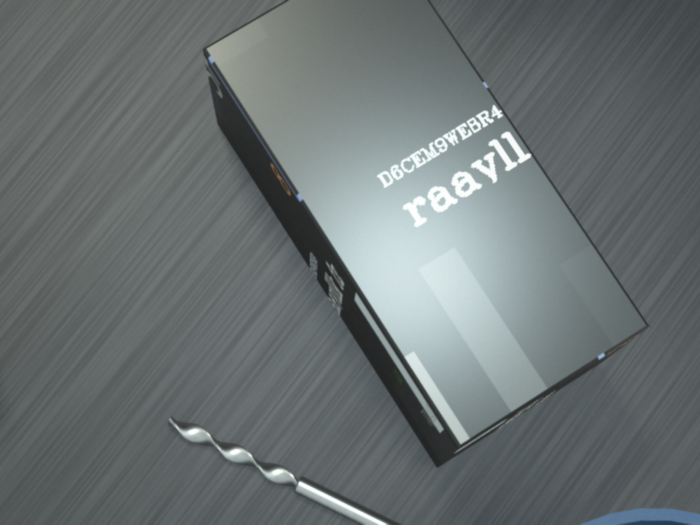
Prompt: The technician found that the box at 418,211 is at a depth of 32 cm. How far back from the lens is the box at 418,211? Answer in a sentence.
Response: It's 32 cm.

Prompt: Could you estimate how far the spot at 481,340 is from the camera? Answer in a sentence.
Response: The camera is 31.5 cm from the spot at 481,340.

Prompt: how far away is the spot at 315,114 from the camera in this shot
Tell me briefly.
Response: Depth: 32.4 cm.

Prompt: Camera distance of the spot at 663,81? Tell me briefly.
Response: Depth: 38.6 cm.

